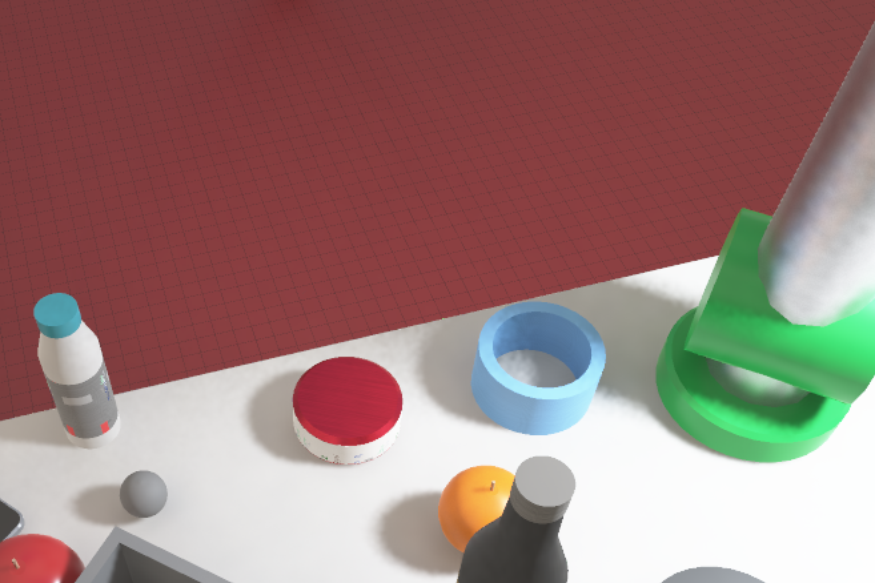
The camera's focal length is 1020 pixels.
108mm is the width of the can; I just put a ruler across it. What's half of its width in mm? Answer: It works out to 54mm.
